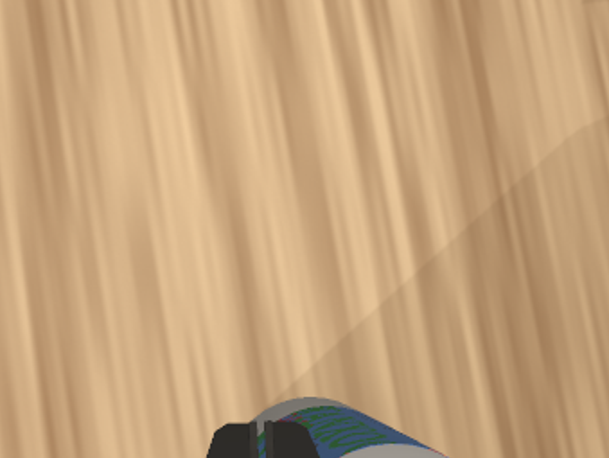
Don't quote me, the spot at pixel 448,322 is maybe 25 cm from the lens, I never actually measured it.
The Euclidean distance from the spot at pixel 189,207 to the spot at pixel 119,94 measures 3 cm.
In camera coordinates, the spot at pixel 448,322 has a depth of 21 cm.
